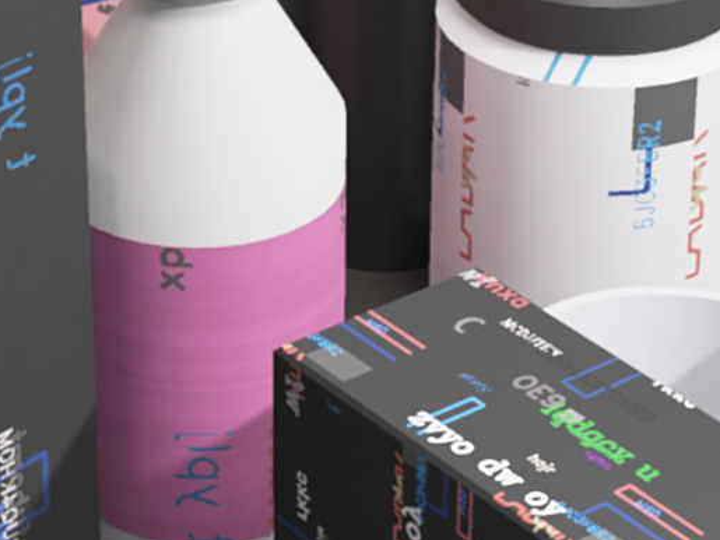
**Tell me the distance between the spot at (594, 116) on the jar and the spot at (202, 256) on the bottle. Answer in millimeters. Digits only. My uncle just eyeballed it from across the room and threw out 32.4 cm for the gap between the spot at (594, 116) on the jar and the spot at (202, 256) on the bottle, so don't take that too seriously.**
111

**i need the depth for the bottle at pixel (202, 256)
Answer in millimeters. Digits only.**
700

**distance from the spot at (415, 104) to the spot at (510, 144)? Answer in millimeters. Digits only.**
62

